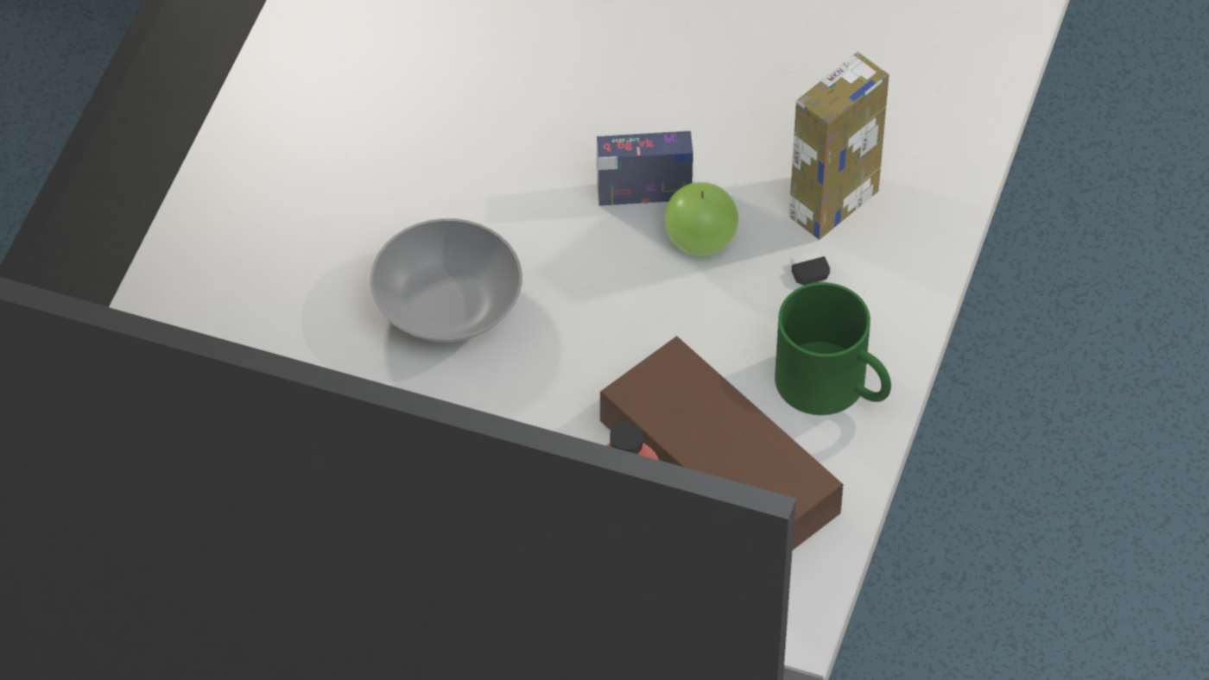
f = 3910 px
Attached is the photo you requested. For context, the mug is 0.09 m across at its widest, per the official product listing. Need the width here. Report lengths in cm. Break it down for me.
Physical span = 9.0 cm, as given
No estimate is needed, so the answer is 9.0 cm.
